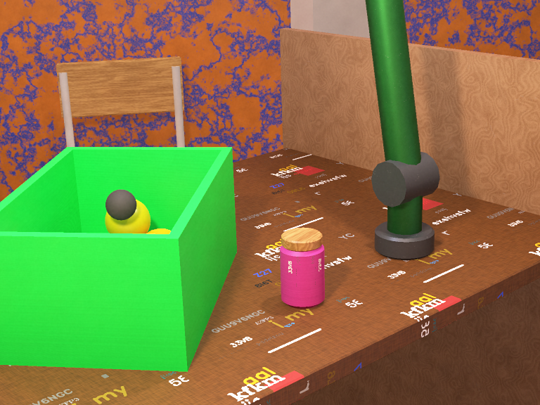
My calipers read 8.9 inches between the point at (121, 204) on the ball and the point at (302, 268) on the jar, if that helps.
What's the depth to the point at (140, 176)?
45.8 inches
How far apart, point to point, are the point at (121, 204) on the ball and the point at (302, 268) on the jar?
8.9 inches
